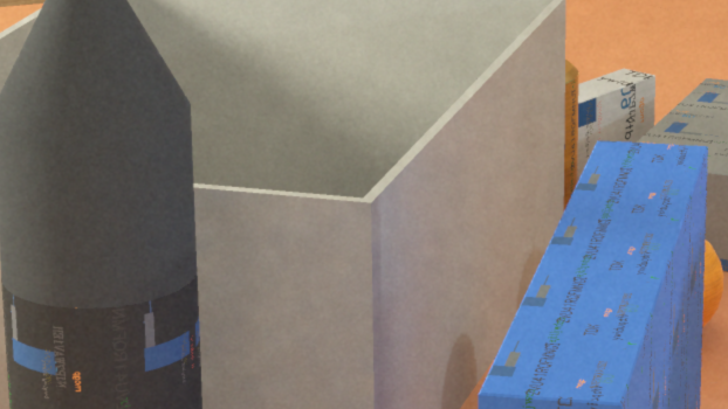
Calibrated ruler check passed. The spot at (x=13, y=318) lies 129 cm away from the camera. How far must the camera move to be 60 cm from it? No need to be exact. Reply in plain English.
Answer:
That would be 69 cm.
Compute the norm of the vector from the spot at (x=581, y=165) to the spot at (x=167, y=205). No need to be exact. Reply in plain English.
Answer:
It comes to 72 cm.
